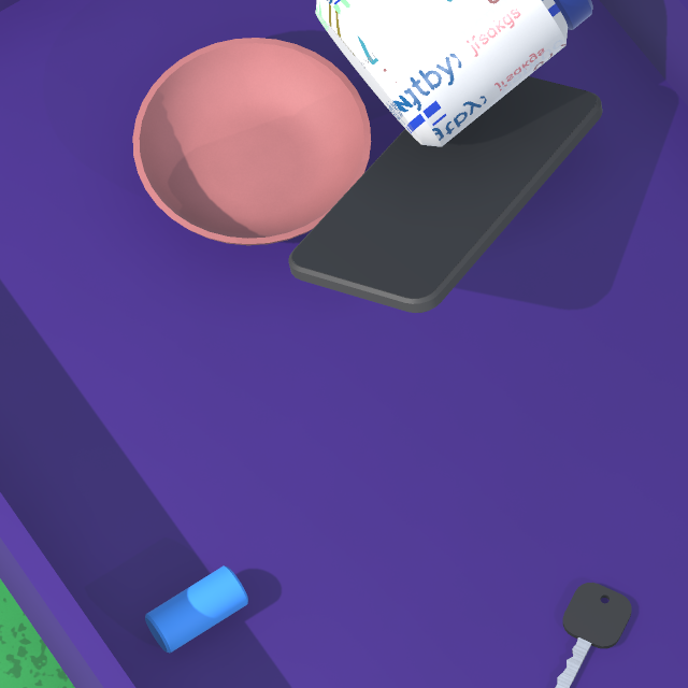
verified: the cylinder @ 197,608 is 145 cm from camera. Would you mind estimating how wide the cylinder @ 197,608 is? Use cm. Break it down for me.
Distance = 145.0 cm (from the question)
Endpoints: (185, 590), (208, 628)
Size in pixels = √((208 − 185)² + (628 − 590)²) = 44 px
Focal length ≈ 3380 px
Actual size = distance × size in pixels / focal length = 145.0 × 44 / 3380 = 1.9 cm
